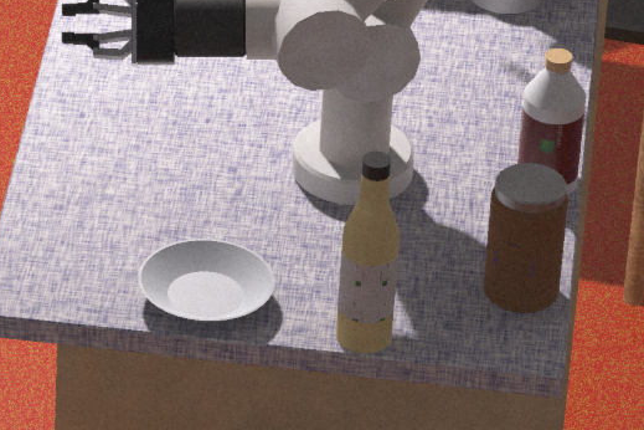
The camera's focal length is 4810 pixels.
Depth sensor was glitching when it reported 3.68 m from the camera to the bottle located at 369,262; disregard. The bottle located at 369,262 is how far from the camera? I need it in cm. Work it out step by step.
Real size: about 5.9 cm
Endpoints: (341, 250), (397, 254)
Size in pixels = sqrt((397 - 341)^2 + (254 - 250)^2) = 56 px
Distance from the camera = focal length * real size / size in pixels = 4810 * 5.9 / 56 = 506.8 cm
